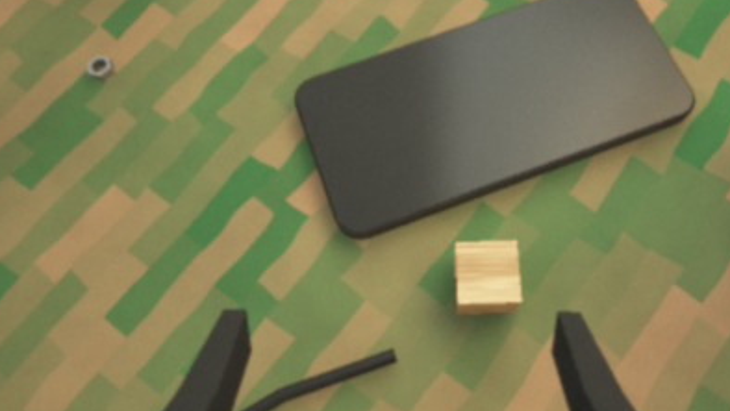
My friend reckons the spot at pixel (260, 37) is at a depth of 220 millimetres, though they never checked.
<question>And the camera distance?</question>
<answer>286 millimetres</answer>
